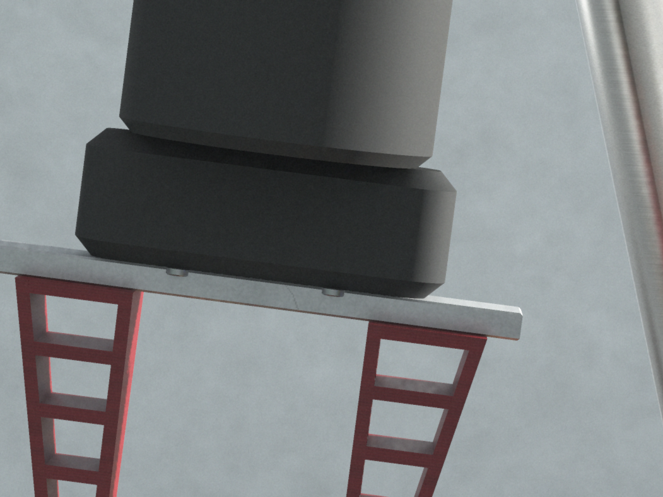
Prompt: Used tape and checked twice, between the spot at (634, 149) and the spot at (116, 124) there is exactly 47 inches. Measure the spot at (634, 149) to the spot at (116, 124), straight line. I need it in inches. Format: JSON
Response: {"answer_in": 47}

